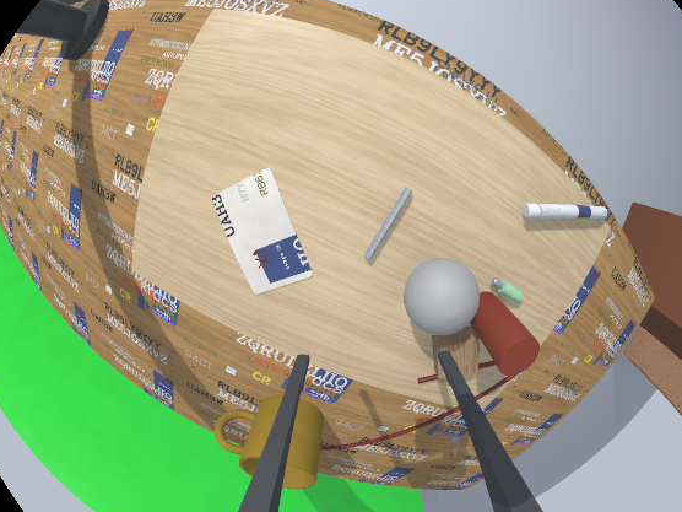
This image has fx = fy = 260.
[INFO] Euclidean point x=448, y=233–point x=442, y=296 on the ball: 5.8 centimetres
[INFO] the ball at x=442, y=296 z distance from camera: 13.9 centimetres
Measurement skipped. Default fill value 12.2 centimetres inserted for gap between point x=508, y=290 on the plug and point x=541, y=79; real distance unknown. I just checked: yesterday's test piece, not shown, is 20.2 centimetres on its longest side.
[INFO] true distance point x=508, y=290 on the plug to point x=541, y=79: 98.3 centimetres
